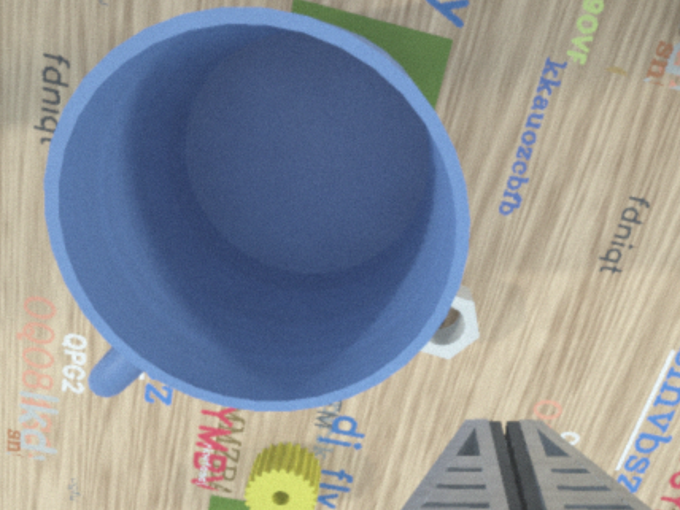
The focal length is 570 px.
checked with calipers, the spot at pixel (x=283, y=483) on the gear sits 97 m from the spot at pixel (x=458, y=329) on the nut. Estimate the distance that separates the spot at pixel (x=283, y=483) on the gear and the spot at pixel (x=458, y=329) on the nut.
About 97 mm, going by the photo. Is 97 m a typo?

